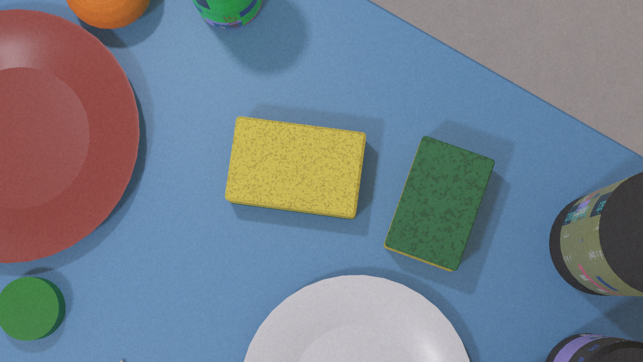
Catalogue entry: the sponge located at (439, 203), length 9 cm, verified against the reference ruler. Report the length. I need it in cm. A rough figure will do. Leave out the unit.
9
